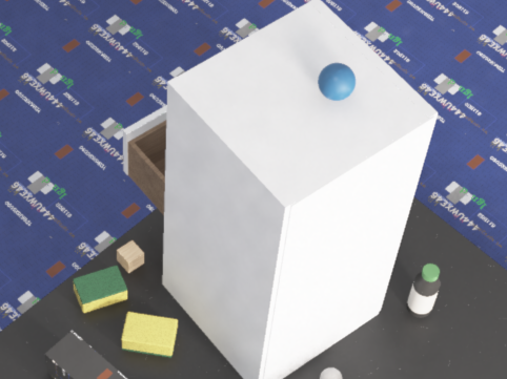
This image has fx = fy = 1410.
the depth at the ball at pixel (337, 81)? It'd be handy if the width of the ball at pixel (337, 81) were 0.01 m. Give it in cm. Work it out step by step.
Real span ≈ 5.4 cm
Endpoints: (318, 81), (355, 81)
Span in pixels = 355 - 318 = 37 px
Distance = focal length × real span / span in pixels = 1410 × 5.4 / 37 = 205.8 cm
